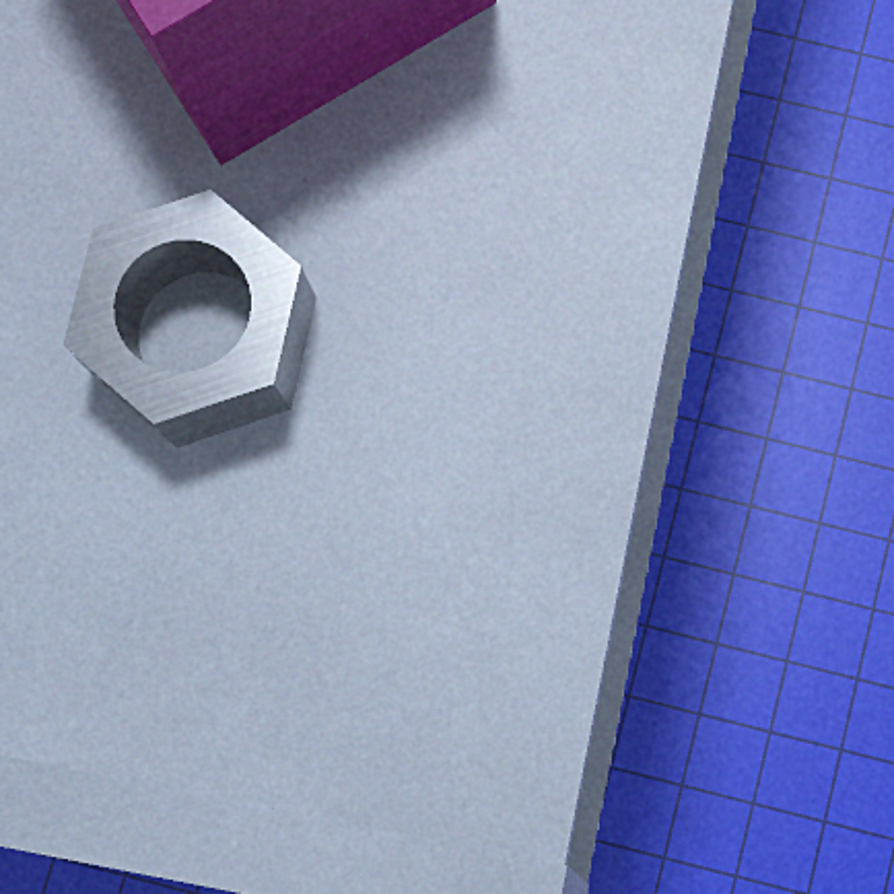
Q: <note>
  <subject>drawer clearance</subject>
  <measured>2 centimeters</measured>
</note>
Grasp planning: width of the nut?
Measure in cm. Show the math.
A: Distance from the camera ≈ 39.5 cm
Opposite edges: (93, 230), (292, 403)
Span in pixels = √((292 − 93)² + (403 − 230)²) = 264 px
Focal length ≈ 2170 px
True span = distance from the camera × span in pixels ÷ focal length = 39.5 × 264 ÷ 2170 = 4.8 cm
